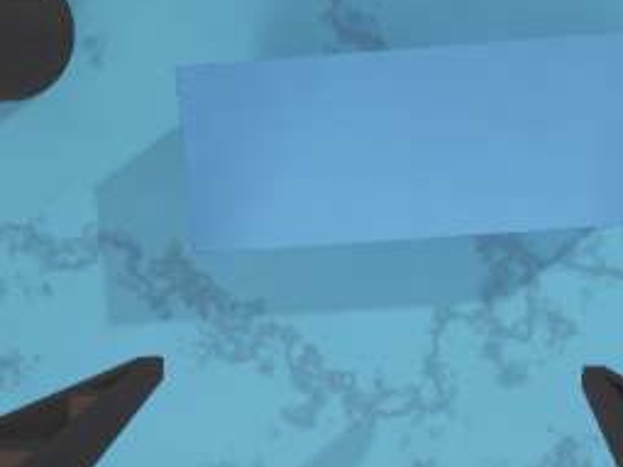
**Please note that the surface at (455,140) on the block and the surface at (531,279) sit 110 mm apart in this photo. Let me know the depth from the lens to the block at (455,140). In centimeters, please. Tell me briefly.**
The camera is 20.9 centimetres from the block at (455,140).

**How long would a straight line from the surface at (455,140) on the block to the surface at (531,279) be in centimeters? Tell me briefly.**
11 centimetres

